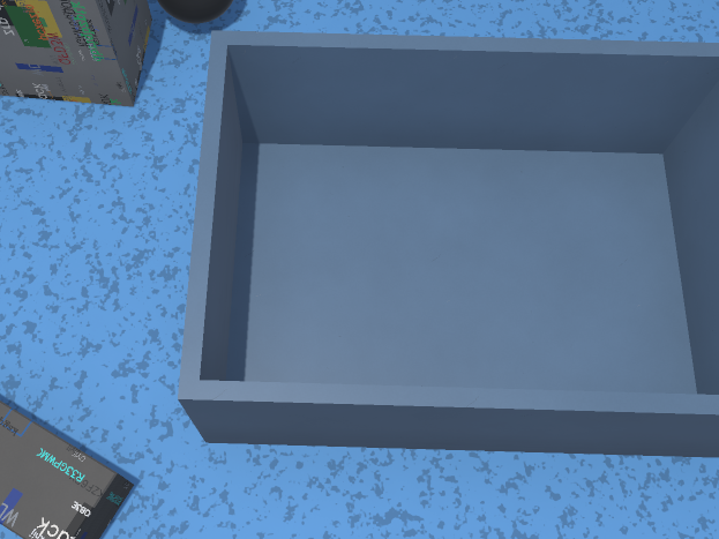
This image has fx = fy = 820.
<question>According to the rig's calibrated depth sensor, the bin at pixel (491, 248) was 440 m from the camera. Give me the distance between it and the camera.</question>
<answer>I think there's been a mix-up: it looks like 444 mm, not 440 m.</answer>
